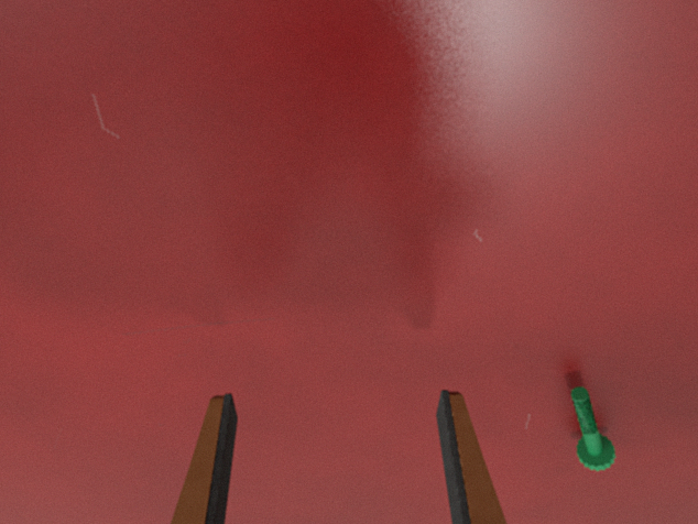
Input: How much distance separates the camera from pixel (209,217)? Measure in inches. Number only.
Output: 4.1
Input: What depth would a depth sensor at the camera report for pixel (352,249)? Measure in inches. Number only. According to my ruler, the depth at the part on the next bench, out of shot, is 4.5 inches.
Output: 4.4
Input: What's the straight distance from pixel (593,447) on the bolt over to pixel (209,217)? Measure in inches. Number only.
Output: 4.5
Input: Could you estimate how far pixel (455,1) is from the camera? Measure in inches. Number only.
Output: 3.1
